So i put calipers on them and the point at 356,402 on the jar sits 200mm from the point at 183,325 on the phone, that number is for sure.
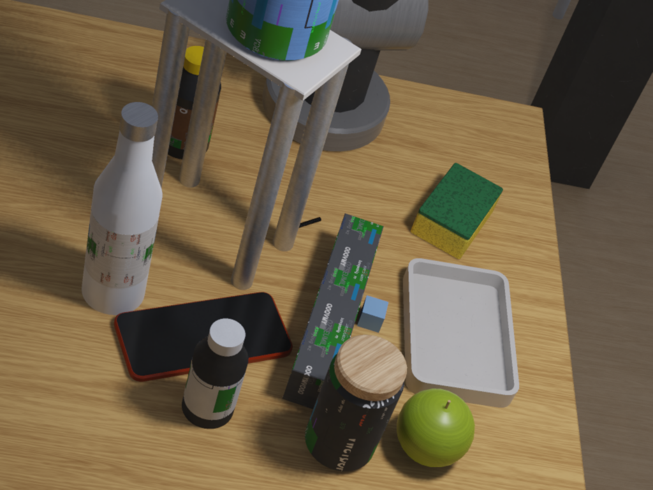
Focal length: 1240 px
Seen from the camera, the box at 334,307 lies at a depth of 1074mm.
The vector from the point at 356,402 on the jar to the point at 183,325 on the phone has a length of 200mm.
